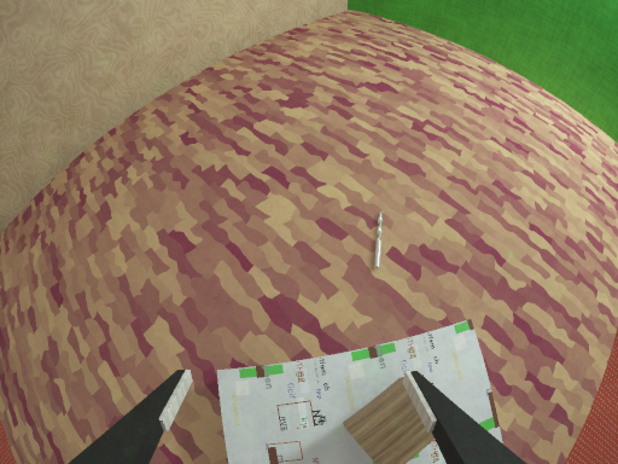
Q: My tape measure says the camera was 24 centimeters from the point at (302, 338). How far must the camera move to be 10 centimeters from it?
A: 14 centimeters
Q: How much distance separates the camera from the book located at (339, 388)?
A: 18.7 centimeters
